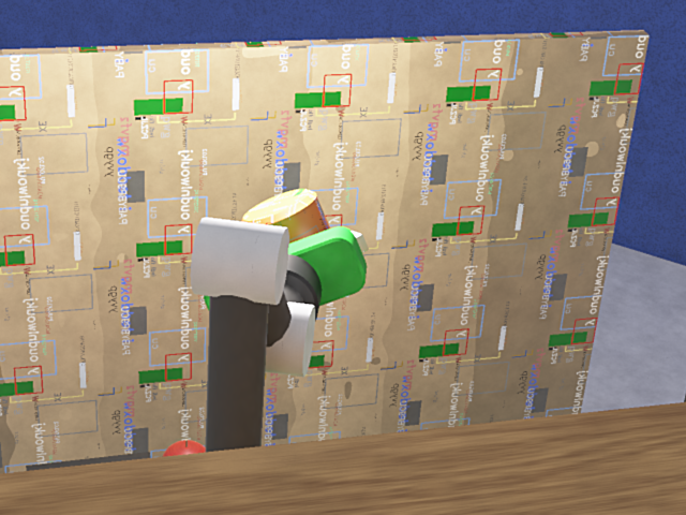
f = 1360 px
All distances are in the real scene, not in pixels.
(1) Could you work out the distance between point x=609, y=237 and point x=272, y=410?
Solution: 58 cm.
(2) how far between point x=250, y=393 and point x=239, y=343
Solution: 4.9 cm.
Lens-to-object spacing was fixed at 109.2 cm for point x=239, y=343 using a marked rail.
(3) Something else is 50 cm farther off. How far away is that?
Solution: 159.2 cm.
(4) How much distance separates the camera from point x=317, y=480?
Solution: 80.9 cm.
